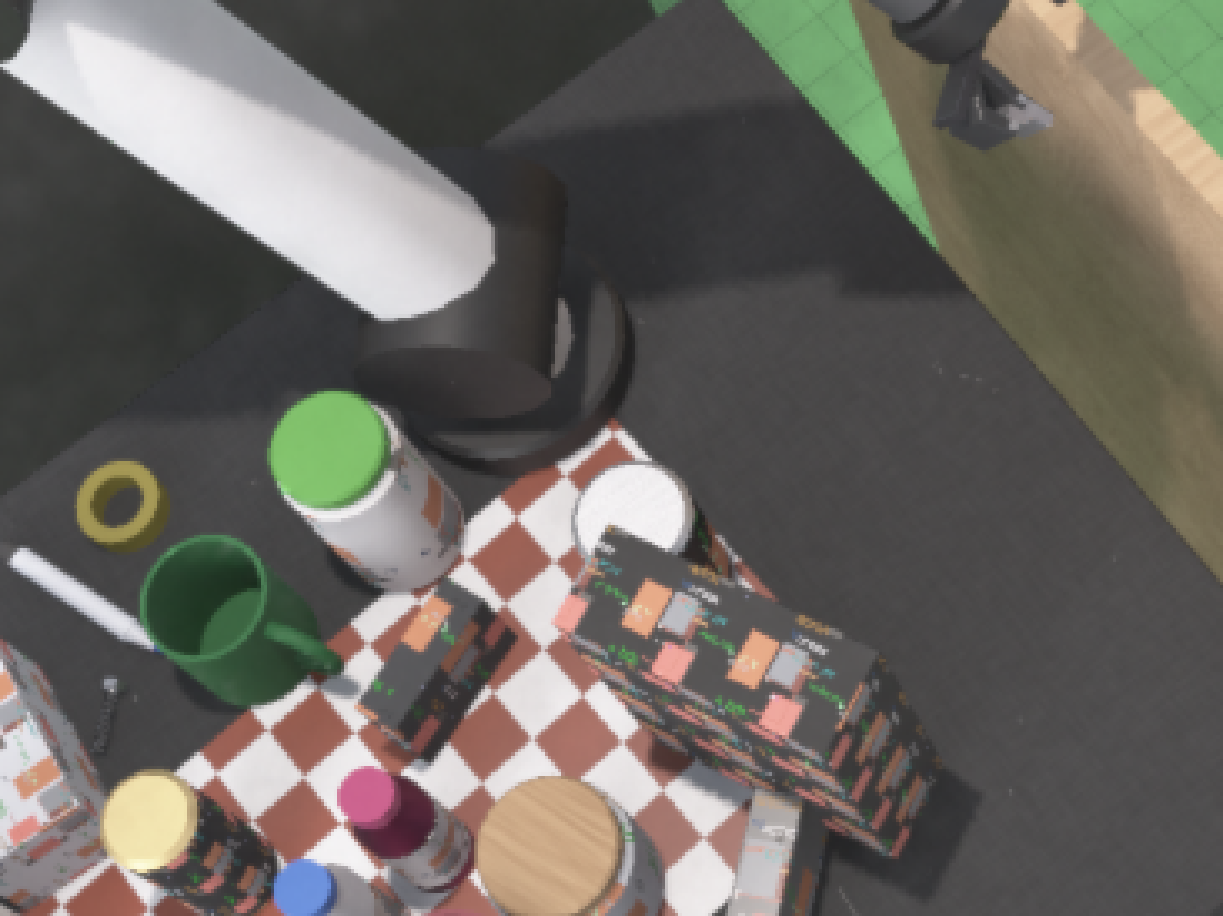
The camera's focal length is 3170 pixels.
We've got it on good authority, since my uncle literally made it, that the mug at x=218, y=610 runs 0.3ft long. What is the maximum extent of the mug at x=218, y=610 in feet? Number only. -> 0.3
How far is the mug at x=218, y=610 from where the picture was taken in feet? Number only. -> 5.2
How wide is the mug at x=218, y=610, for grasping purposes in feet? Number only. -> 0.2
